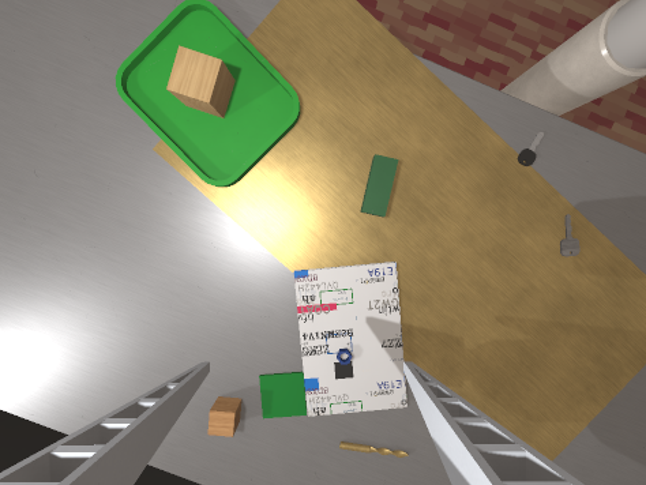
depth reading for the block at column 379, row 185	0.35 metres
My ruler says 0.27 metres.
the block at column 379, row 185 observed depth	0.27 metres
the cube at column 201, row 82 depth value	0.24 metres
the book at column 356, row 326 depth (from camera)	0.28 metres
